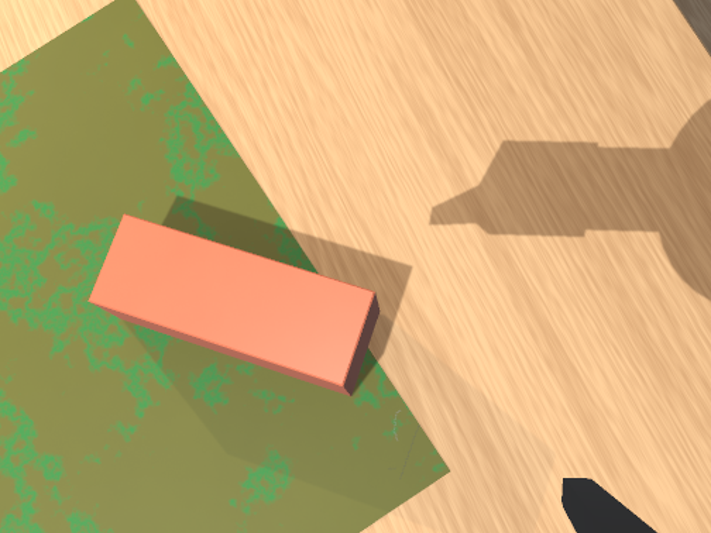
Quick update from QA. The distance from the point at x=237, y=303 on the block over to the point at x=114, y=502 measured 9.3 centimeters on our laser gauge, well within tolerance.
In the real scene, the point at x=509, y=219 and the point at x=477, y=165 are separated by 2.6 centimeters, point to point.
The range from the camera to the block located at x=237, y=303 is 28.5 centimeters.
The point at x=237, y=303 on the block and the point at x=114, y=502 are 9.3 centimeters apart.
